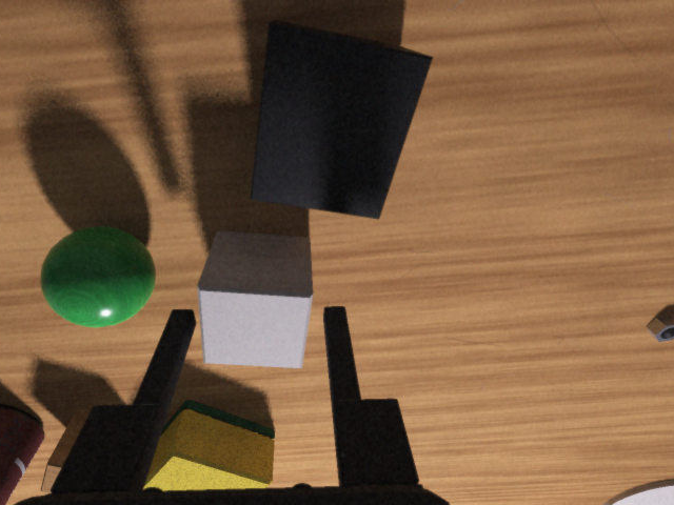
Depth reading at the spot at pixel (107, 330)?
About 0.191 m
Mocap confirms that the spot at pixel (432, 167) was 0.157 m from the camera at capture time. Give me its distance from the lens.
0.157 m
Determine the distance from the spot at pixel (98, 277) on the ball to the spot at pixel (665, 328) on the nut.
About 0.285 m
